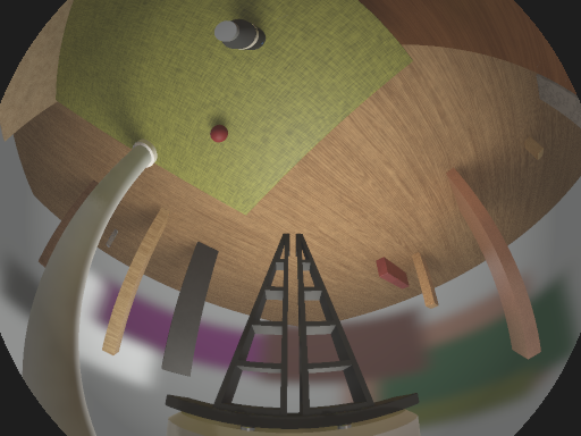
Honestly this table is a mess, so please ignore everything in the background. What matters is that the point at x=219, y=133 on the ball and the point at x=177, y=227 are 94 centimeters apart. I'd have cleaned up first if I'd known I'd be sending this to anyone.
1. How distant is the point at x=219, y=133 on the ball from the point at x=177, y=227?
94 centimeters
